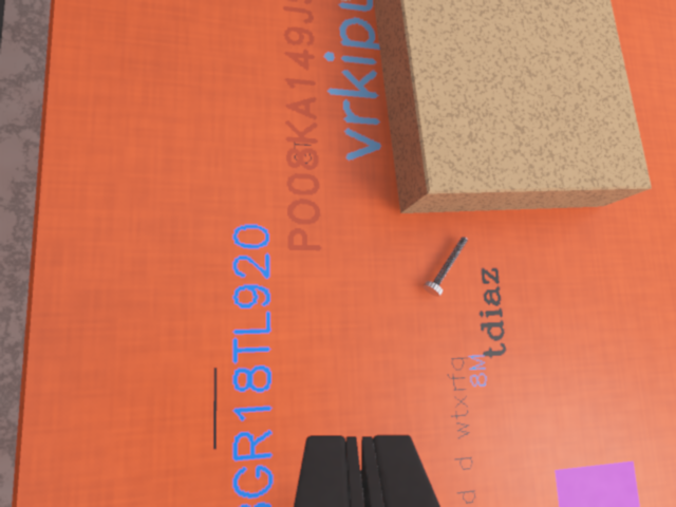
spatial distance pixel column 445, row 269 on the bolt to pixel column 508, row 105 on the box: 6.5 centimeters
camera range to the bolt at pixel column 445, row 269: 18.8 centimeters
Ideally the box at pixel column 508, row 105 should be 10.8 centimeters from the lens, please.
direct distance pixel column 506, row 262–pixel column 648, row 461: 9.7 centimeters
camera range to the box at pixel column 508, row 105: 18.4 centimeters
